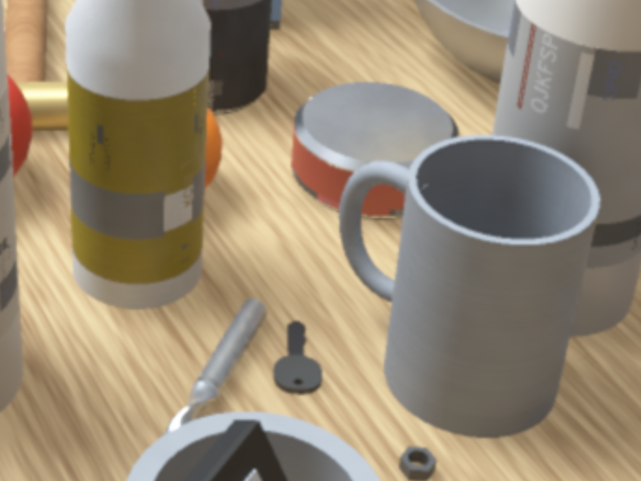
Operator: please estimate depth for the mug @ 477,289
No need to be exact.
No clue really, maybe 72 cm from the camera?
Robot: 57 cm
